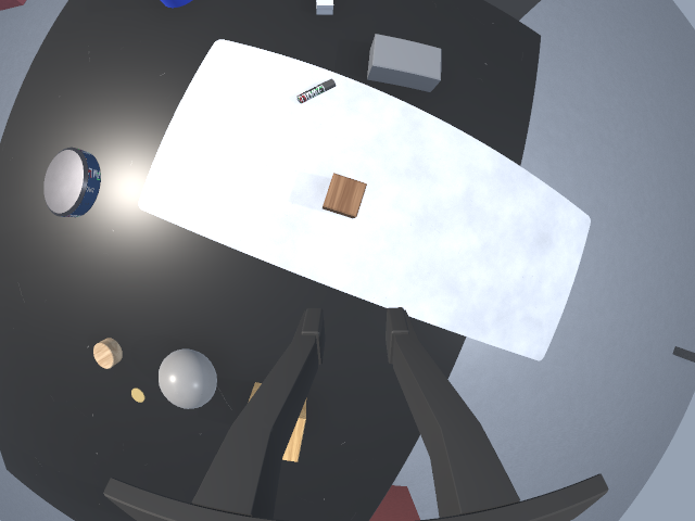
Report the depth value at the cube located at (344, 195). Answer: 11.5 inches
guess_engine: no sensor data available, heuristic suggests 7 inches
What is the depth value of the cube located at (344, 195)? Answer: 11.5 inches
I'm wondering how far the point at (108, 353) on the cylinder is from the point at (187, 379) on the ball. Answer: 5.2 inches
